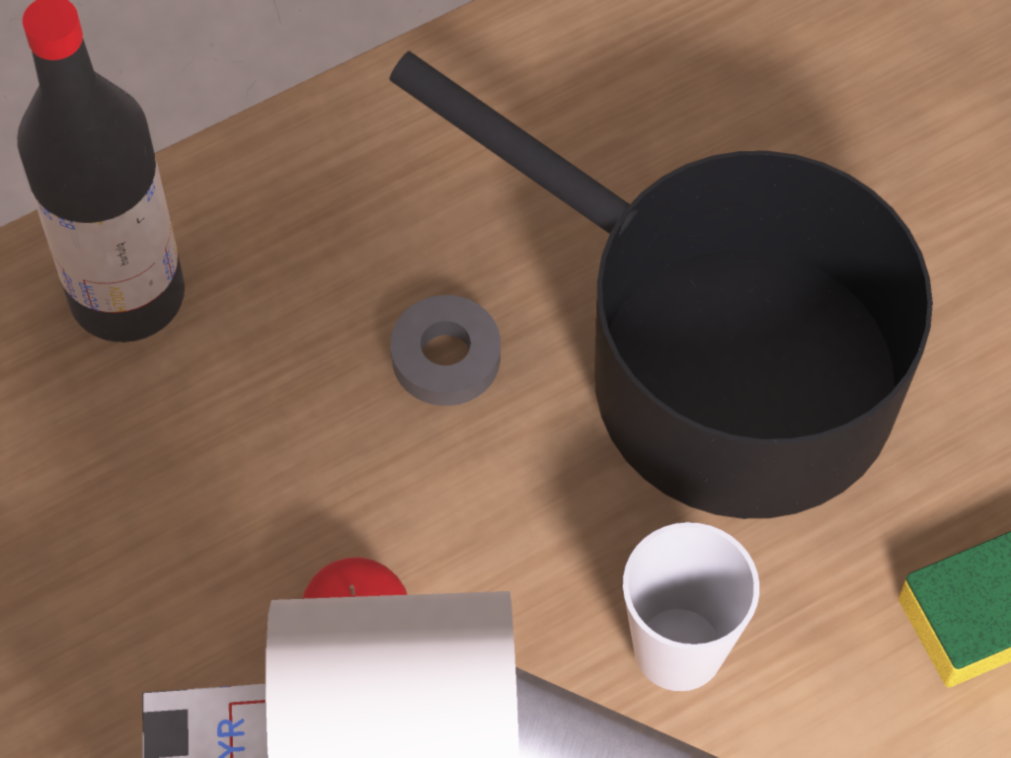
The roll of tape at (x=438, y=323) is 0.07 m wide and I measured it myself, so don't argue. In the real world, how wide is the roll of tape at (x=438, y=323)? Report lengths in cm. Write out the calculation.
Physical size = 7.0 cm (your figure)
No estimate is needed, so the answer is 7.0 cm.
